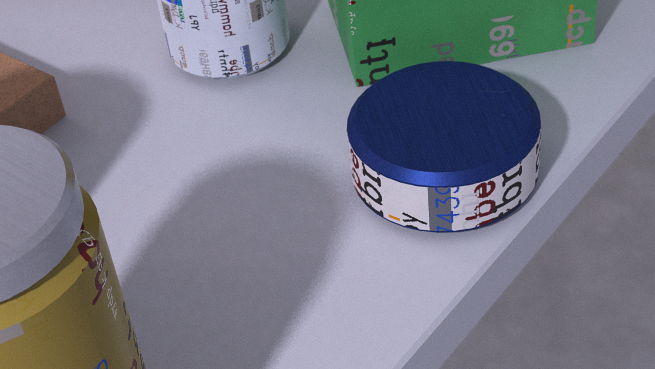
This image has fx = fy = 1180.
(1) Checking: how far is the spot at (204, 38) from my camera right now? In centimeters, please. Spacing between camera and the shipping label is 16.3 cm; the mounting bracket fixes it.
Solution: 58.6 cm
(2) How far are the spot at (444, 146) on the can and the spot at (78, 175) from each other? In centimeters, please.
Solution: 18 cm
